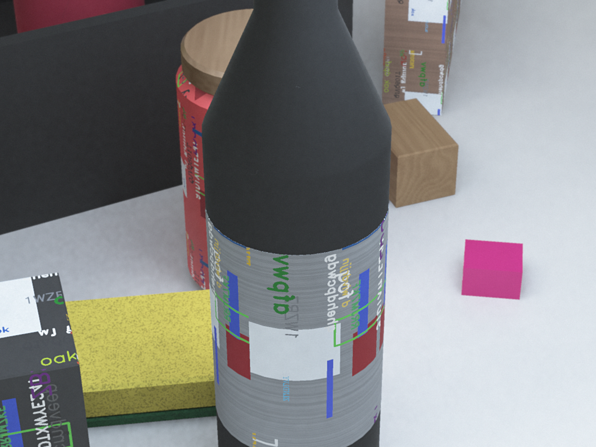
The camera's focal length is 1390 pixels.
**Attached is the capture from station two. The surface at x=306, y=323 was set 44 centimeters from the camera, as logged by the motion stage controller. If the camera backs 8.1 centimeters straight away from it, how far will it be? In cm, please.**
52.1 centimeters.

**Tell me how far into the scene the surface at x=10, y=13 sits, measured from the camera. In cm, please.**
Around 81.1 centimeters.

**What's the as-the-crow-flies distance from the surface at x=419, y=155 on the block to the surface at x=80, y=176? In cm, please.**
Around 15.6 centimeters.

